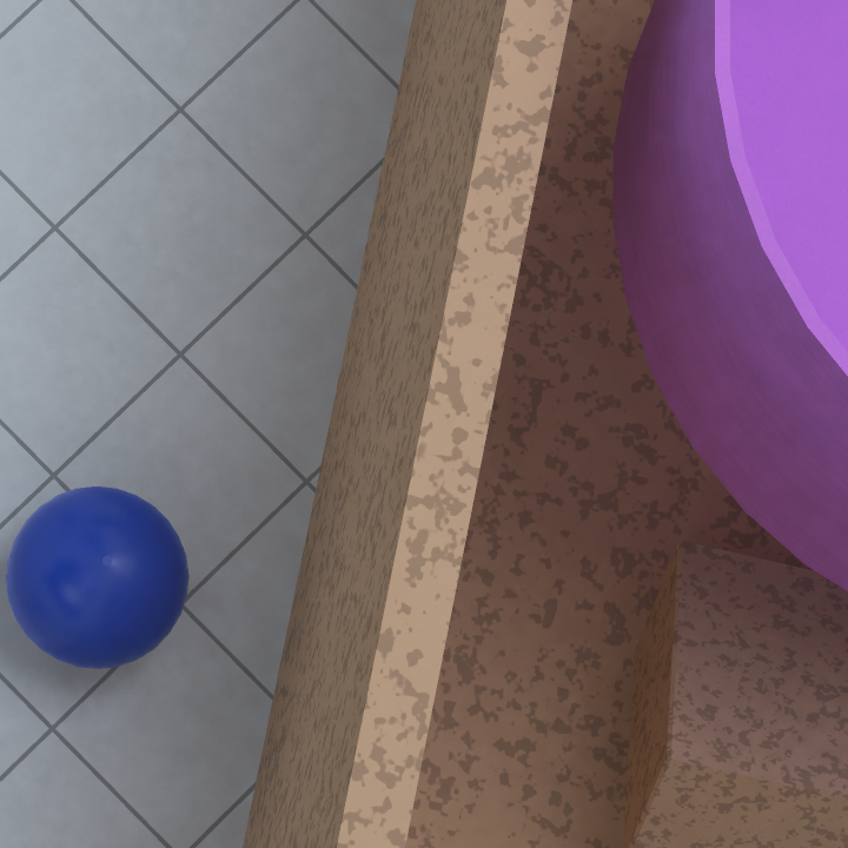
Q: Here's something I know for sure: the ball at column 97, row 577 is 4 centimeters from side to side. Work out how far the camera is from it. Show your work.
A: Physical span: about 4.0 cm, as given
Endpoints: (20, 530), (173, 624)
Apparent span = sqrt((173 - 20)^2 + (624 - 530)^2) = 180 px
Focal length: about 5290 px
Distance from the camera = focal length * physical span / apparent span = 5290 * 4.0 / 180 = 117.6 cm
